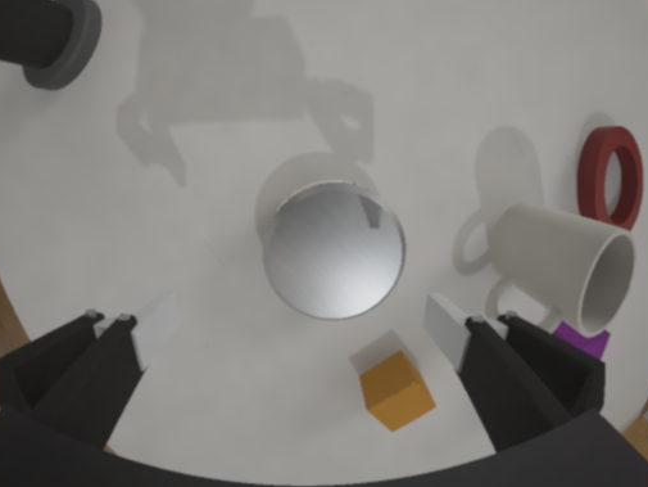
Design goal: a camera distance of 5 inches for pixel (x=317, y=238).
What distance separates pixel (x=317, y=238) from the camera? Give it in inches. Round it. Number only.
6

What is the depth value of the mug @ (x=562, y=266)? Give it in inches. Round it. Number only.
5

